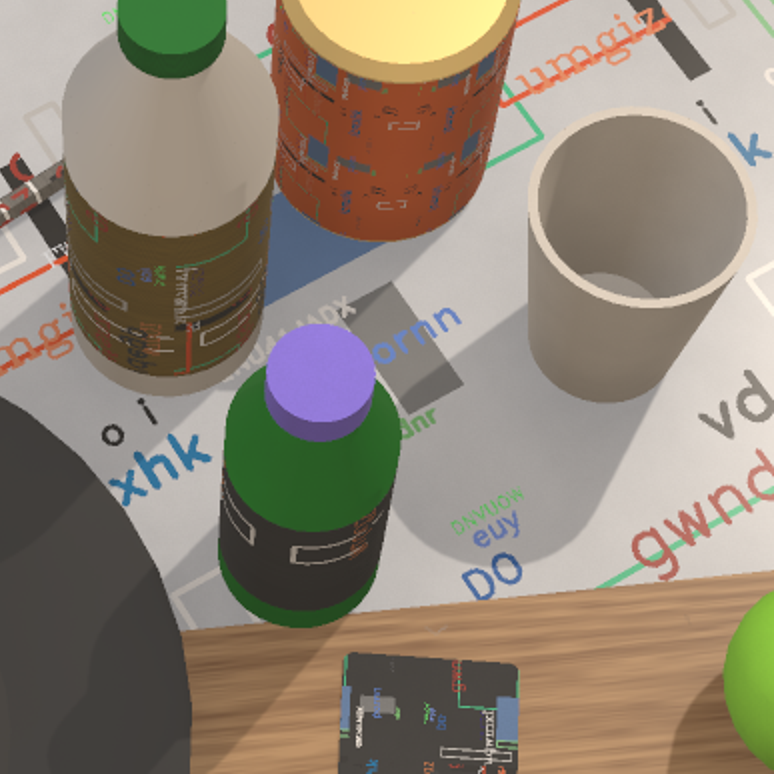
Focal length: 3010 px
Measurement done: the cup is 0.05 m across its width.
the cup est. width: 0.05 m
